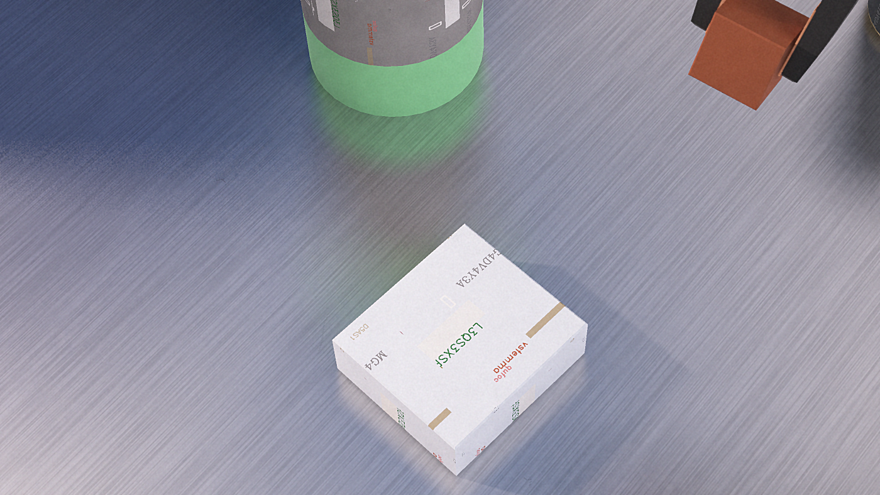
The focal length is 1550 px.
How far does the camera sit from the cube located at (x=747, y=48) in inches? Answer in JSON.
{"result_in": 19}
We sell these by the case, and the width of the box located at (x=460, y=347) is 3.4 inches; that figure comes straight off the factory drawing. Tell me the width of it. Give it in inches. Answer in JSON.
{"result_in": 3.4}
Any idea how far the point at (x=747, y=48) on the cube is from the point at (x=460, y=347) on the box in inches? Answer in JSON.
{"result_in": 8.9}
